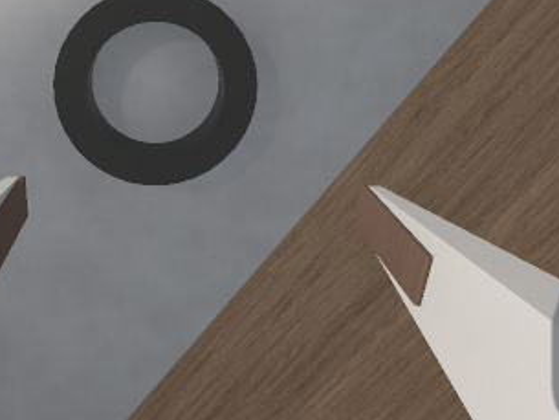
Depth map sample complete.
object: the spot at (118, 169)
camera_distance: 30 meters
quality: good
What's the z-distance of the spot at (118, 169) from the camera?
It looks closer to 0.249 meters, so I'd double-check that 30 meters.
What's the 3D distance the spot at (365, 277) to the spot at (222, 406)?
0.56 meters
